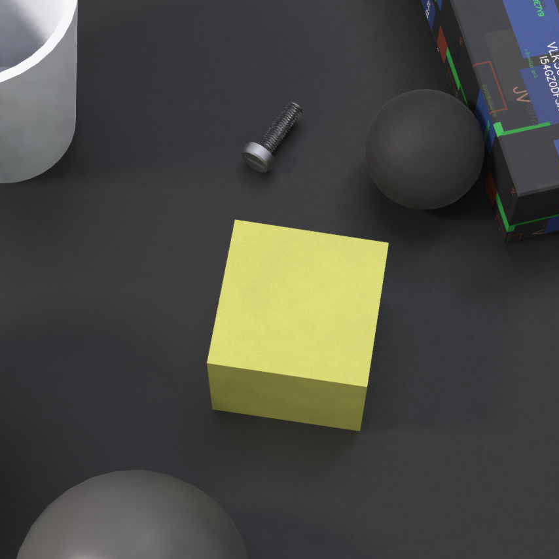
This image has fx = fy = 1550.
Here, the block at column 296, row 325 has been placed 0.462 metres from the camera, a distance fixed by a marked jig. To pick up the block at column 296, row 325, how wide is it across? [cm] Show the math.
Depth: about 46.2 cm, as given
Opposite edges: (217, 313), (373, 337)
Apparent size = sqrt((373 - 217)^2 + (337 - 313)^2) = 158 px
Actual size = depth * apparent size / focal length = 46.2 * 158 / 1550 = 4.7 cm
